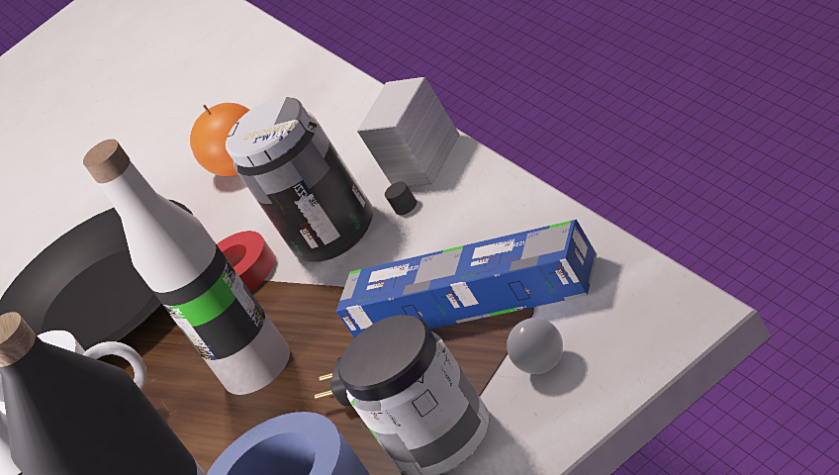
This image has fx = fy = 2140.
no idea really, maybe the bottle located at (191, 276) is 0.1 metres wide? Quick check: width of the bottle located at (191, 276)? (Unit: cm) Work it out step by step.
Depth ≈ 161.0 cm
Edge pixels: (150, 287), (213, 241)
Apparent size = √((213 - 150)² + (287 - 241)²) = 78 px
Actual size = depth · apparent size / focal length = 161.0 · 78 / 2140 = 5.9 cm
